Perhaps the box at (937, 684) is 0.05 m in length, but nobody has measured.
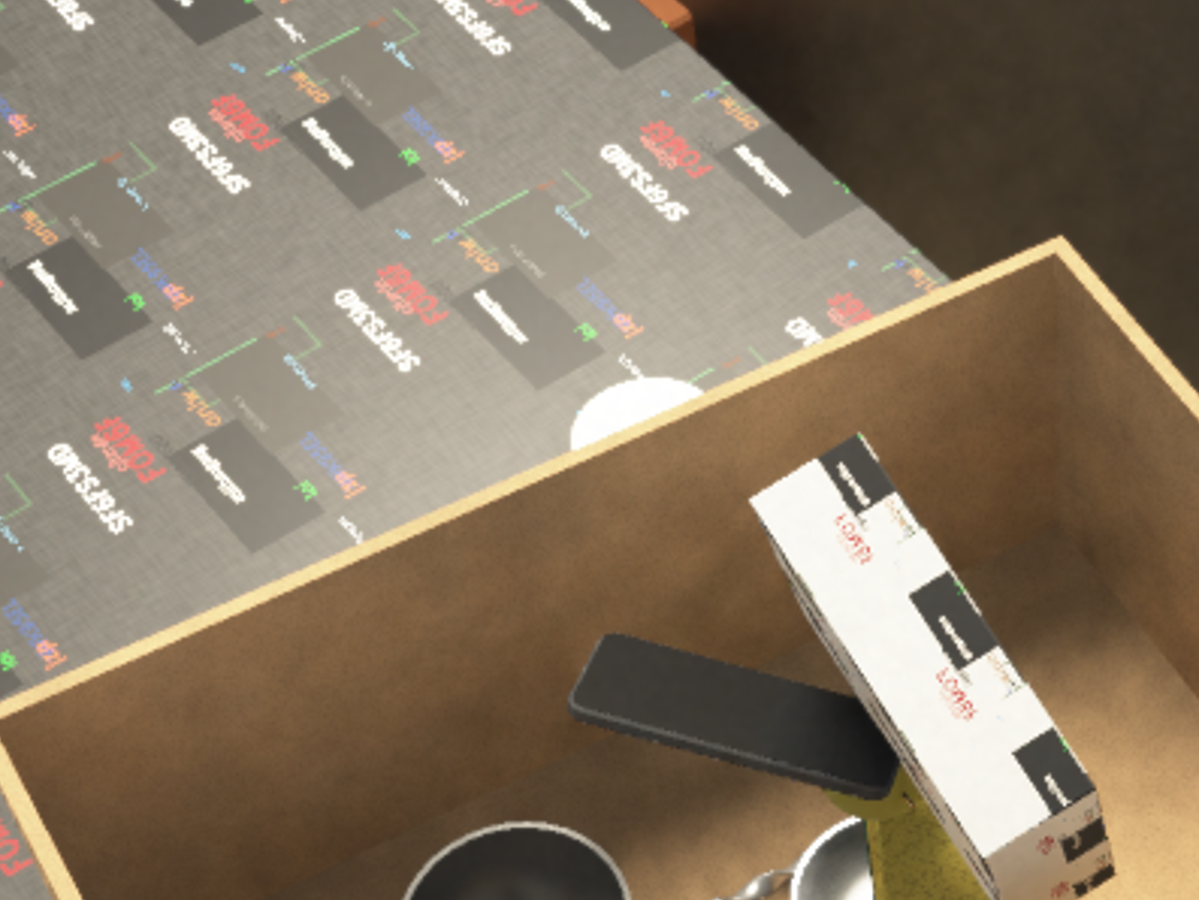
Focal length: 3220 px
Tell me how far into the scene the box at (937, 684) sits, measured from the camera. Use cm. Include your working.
Real span ≈ 24.4 cm
Edges: (799, 468), (1077, 896)
Apparent span = √((1077 - 799)² + (896 - 468)²) = 510 px
Distance = focal length × real span / apparent span = 3220 × 24.4 / 510 = 154.1 cm
